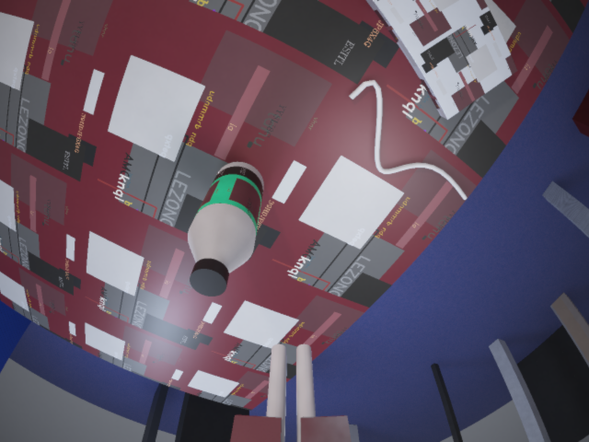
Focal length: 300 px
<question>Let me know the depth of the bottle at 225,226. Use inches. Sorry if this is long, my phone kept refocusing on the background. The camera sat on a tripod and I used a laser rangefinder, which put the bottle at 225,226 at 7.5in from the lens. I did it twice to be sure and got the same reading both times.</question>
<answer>7.5</answer>
